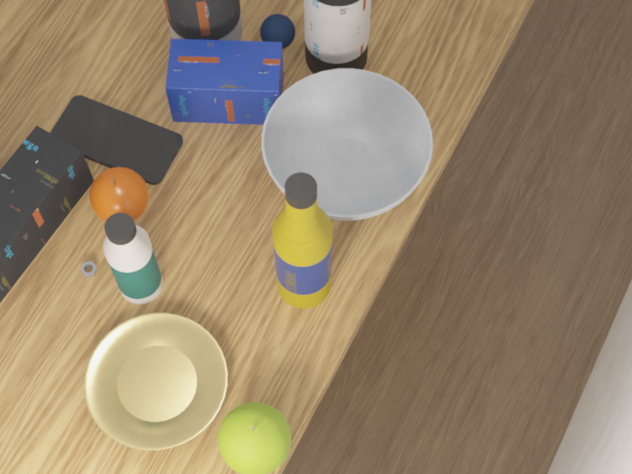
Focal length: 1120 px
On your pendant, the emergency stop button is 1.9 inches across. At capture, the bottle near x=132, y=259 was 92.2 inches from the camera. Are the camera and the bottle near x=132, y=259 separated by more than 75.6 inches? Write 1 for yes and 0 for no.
1
